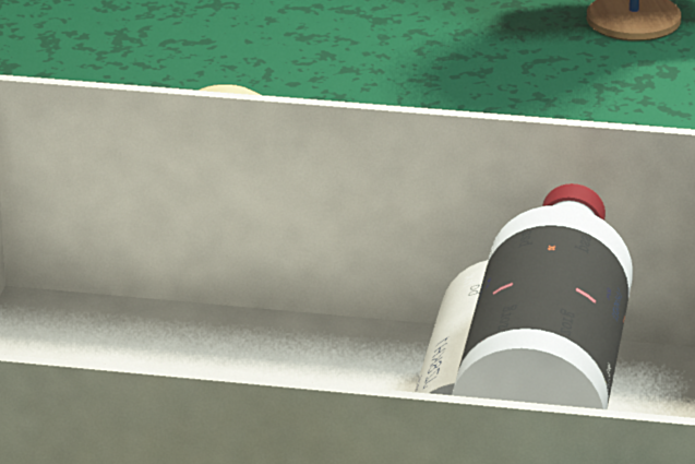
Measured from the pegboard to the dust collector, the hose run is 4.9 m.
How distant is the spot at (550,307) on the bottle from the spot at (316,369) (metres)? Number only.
0.22
